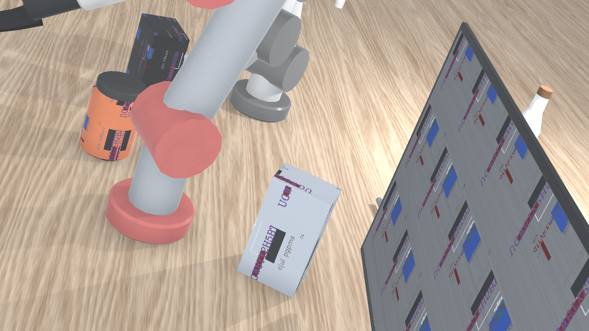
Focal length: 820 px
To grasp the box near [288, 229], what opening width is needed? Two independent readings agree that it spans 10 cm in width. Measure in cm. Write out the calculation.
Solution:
True size = 10.0 cm (given)
There's nothing to calculate: the width is 10.0 cm.
